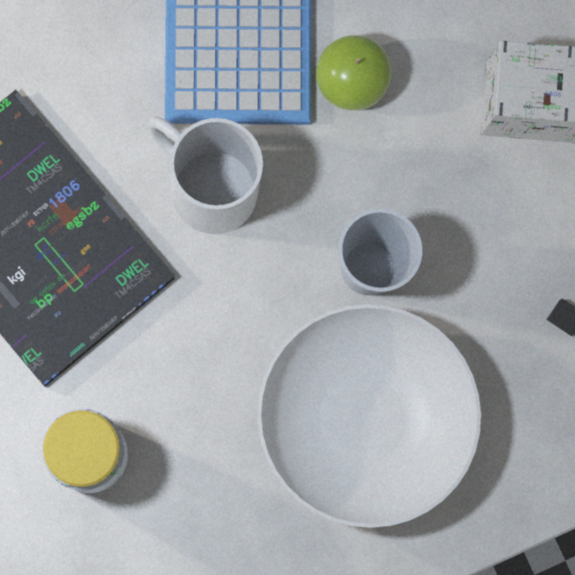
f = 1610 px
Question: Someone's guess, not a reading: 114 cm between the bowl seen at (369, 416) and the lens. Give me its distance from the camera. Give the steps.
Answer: True span ≈ 18.8 cm
Endpoints: (290, 336), (447, 494)
Span in pixels = √((447 - 290)² + (494 - 336)²) = 223 px
Distance from the camera = focal length × true span / span in pixels = 1610 × 18.8 / 223 = 135.7 cm
